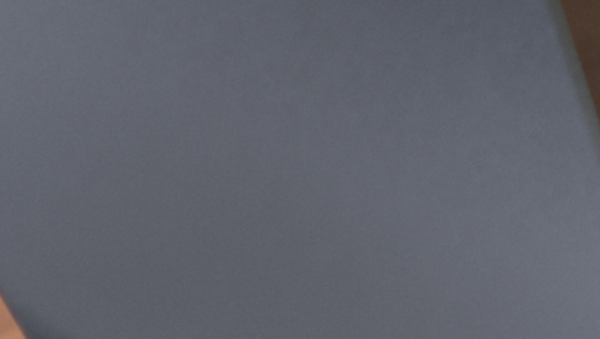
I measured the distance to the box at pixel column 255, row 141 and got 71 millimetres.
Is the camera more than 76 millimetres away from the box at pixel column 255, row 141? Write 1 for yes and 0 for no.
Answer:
0
